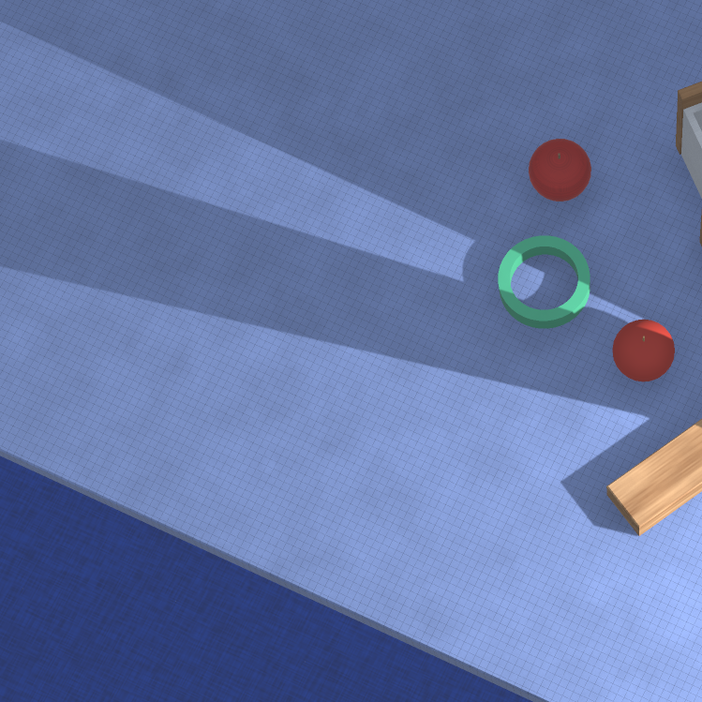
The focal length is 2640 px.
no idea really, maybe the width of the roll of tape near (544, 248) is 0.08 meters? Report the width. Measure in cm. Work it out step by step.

Depth ≈ 292.0 cm
Edges: (498, 282), (589, 282)
Size in pixels = 589 − 498 = 91 px
Actual size = depth × size in pixels / focal length = 292.0 × 91 / 2640 = 10.1 cm
